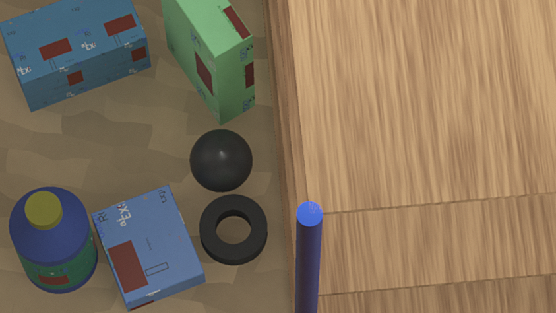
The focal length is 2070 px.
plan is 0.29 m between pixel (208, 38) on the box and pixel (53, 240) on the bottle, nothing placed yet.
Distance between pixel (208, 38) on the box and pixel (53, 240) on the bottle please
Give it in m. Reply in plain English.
A straight line from pixel (208, 38) on the box to pixel (53, 240) on the bottle would be 0.21 m long.
